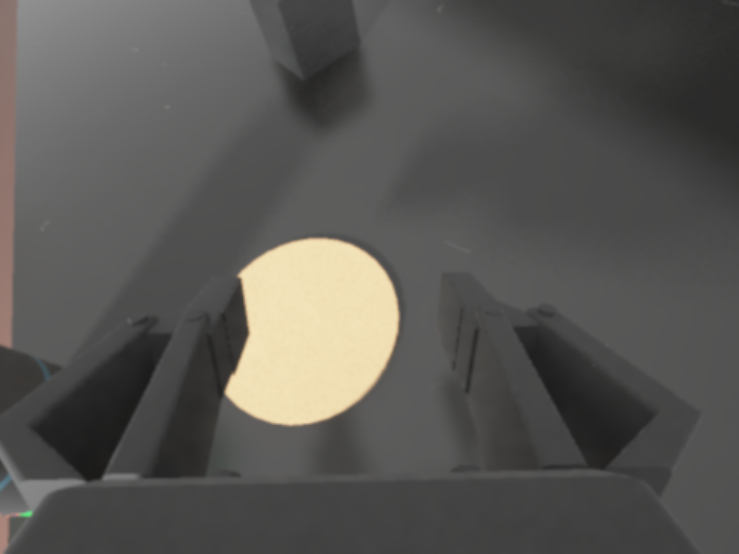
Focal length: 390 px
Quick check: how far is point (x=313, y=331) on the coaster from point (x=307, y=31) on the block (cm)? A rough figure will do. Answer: 24 cm
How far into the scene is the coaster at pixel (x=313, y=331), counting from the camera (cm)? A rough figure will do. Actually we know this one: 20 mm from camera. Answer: I think there's been a mix-up: it looks like 20 cm, not 20 mm.
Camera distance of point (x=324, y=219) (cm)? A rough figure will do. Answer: 24 cm
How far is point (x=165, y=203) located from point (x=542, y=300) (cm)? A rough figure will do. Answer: 26 cm
